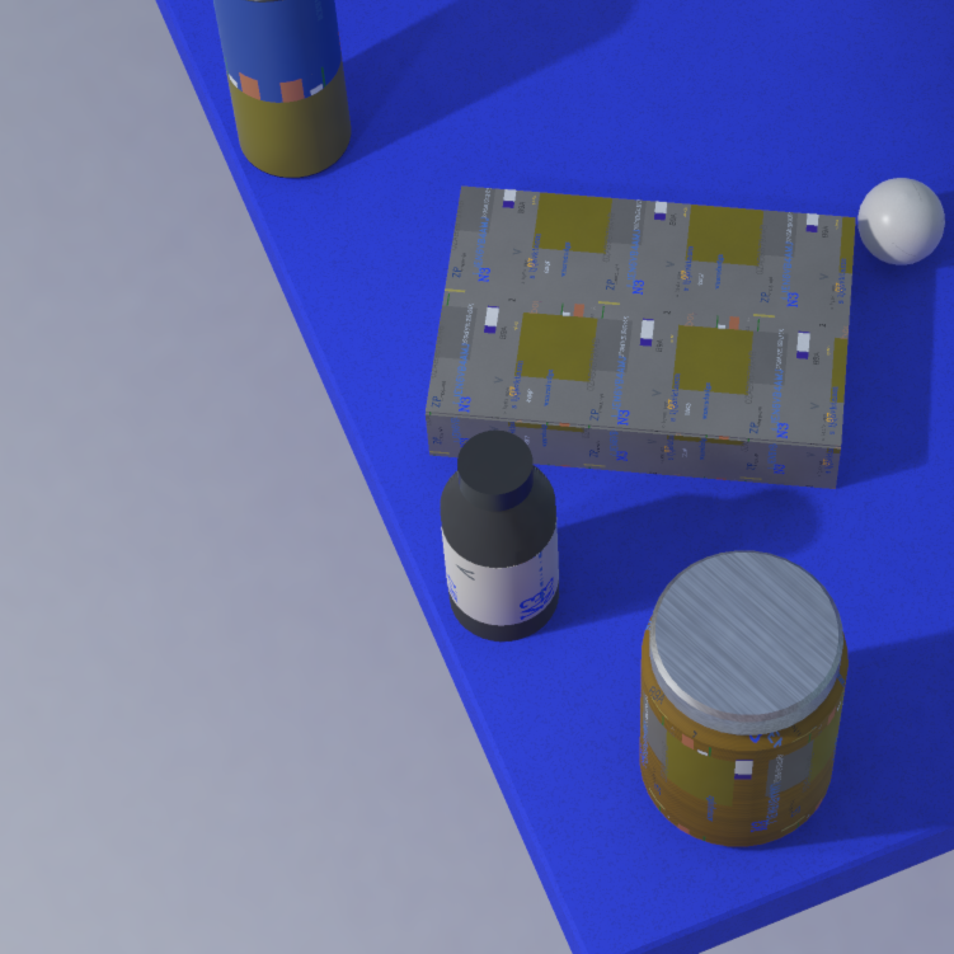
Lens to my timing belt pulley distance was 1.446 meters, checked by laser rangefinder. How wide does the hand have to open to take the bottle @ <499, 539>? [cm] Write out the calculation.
Distance ≈ 112.2 cm
Edge pixels: (444, 538), (556, 533)
Apparent size = √((556 - 444)² + (538 - 533)²) = 112 px
Focal length ≈ 2780 px
Physical size = distance · apparent size / focal length = 112.2 · 112 / 2780 = 4.5 cm
